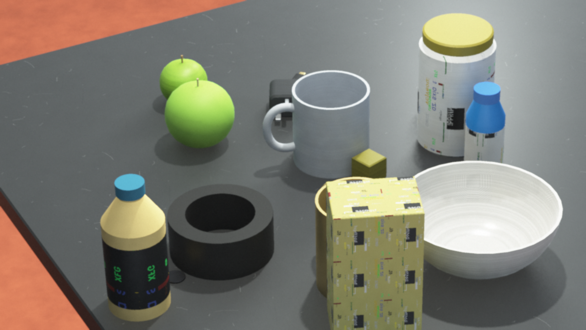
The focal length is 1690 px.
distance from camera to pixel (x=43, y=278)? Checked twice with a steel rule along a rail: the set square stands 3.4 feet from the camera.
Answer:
9.5 feet
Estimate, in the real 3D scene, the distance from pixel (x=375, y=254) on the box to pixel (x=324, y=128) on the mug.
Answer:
1 foot
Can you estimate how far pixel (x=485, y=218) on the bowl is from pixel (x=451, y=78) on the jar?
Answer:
0.6 feet
